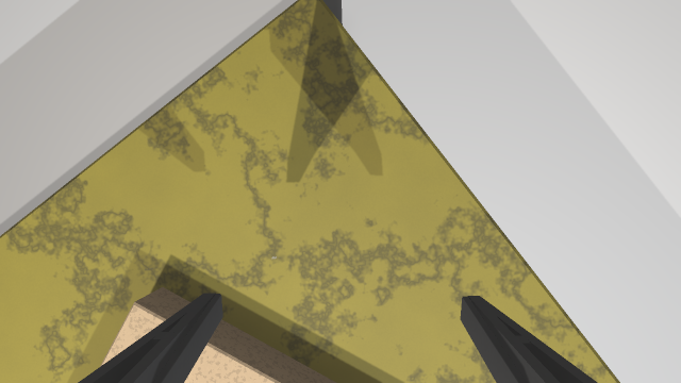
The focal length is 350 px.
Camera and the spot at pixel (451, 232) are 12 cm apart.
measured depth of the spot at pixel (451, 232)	12 cm
